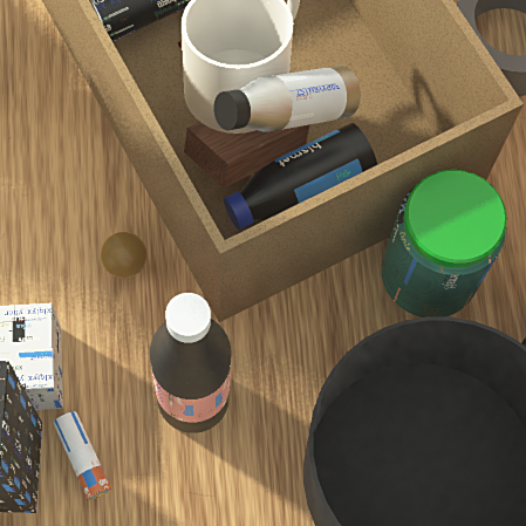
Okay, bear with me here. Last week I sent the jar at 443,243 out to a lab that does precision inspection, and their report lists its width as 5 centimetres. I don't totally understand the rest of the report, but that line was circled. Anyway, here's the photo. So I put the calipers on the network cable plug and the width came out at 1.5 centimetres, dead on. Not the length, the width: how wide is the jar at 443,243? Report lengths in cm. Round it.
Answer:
5 centimetres
